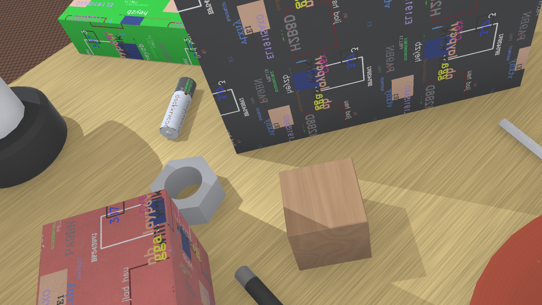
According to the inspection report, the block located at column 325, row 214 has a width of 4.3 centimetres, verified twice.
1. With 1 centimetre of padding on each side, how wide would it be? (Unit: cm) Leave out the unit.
6.3
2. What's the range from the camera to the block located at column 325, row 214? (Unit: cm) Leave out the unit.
27.2
